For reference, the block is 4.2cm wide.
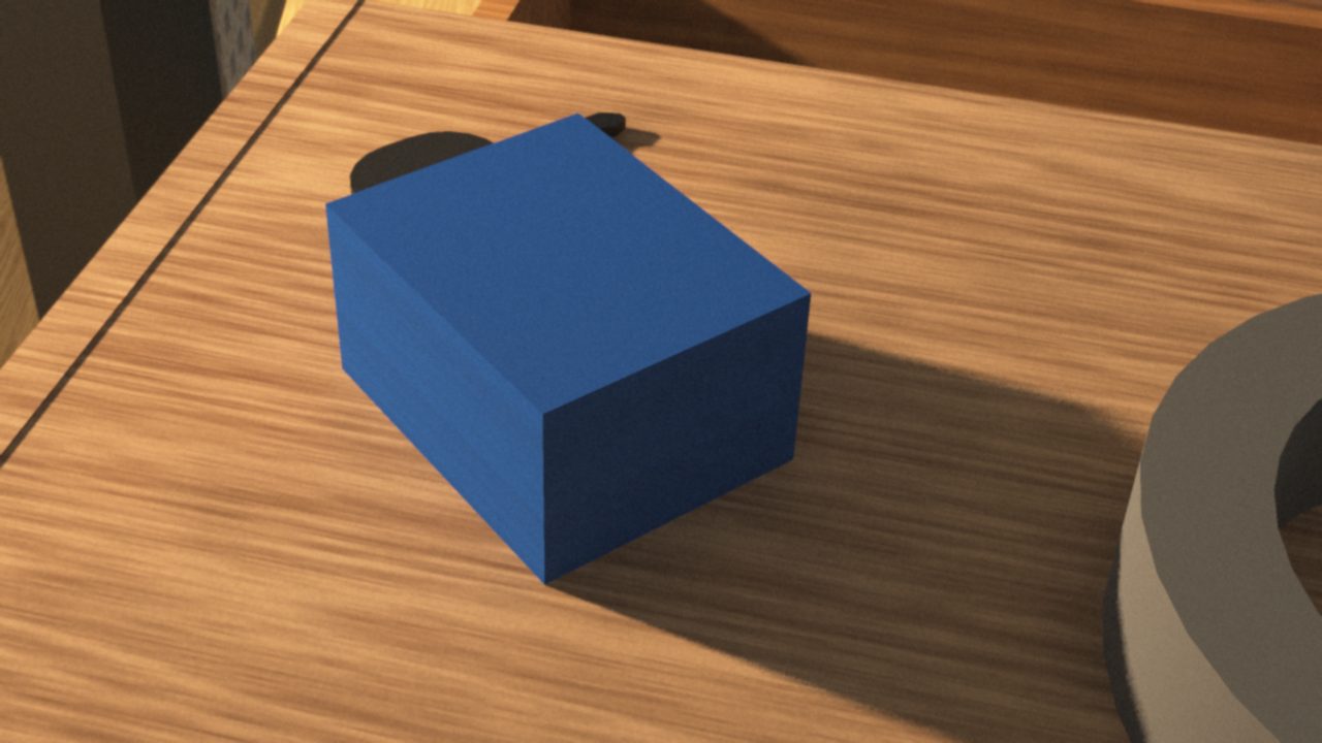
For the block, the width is 4.2cm.
